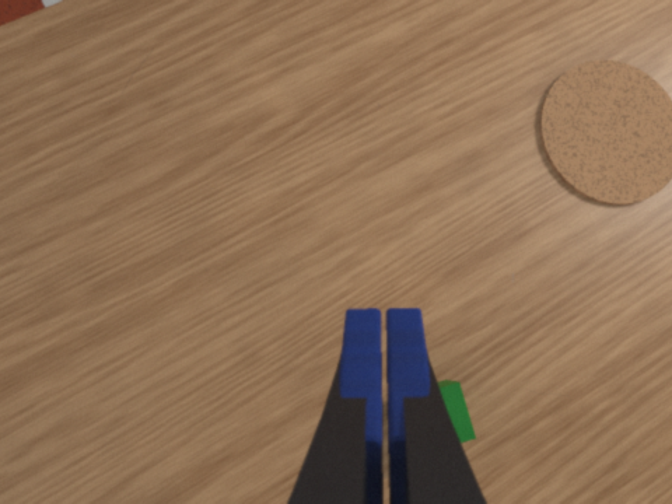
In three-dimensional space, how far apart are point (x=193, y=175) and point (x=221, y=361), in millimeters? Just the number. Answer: 116
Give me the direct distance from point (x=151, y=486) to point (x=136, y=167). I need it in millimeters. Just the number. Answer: 188
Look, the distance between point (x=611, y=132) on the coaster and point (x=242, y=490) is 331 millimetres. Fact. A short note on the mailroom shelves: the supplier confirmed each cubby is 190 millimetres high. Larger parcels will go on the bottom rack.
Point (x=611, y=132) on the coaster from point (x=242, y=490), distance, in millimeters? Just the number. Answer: 331
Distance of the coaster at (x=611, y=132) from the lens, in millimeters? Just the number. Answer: 394
